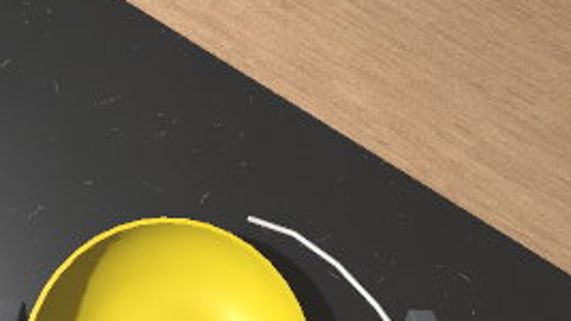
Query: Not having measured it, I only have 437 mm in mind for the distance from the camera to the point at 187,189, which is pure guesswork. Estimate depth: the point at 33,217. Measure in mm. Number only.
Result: 342
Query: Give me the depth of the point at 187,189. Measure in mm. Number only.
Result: 378
